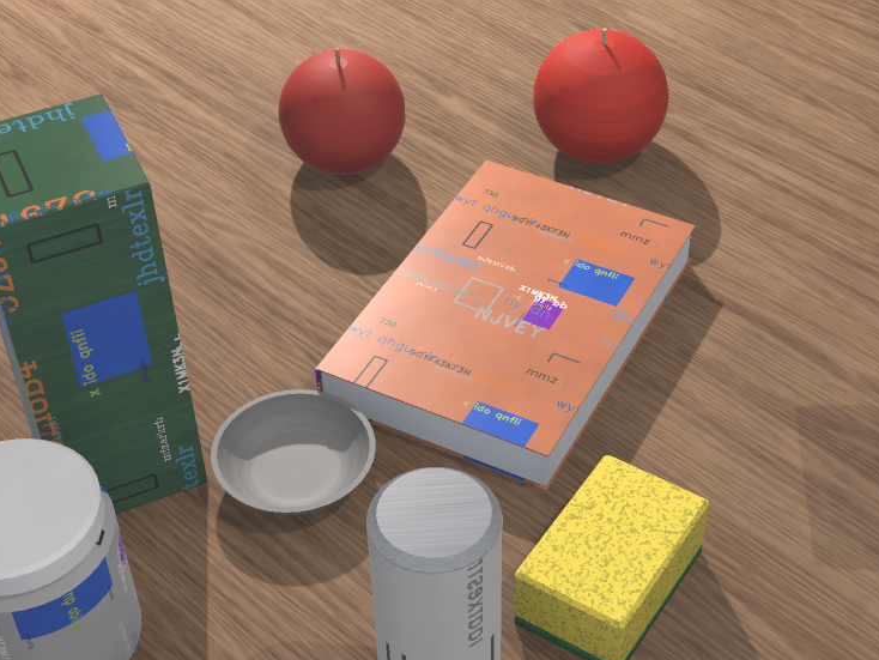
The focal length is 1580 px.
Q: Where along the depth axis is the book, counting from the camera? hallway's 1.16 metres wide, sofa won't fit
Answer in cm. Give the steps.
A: Actual size ≈ 13.8 cm
Edges: (413, 249), (617, 377)
Apparent size = sqrt((617 - 413)^2 + (377 - 249)^2) = 241 px
Depth = focal length * actual size / apparent size = 1580 * 13.8 / 241 = 90.5 cm
